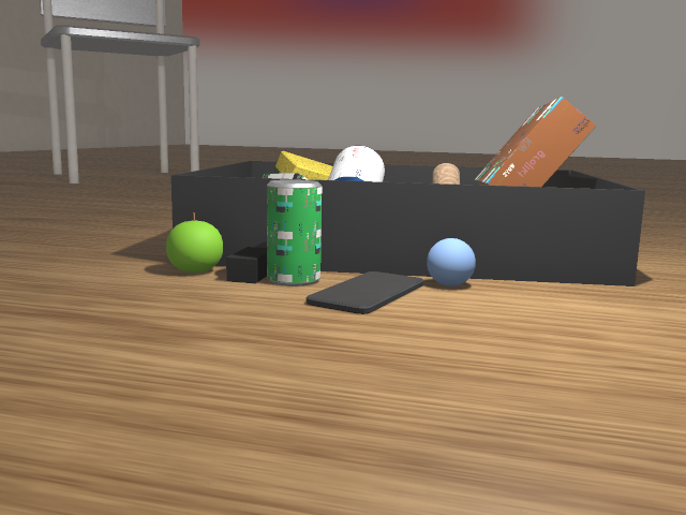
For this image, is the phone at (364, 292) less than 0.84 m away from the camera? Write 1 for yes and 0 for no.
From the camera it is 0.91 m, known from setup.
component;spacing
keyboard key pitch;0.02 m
0.
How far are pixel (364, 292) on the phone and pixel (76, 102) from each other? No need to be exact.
Straight line: 5.33 m.
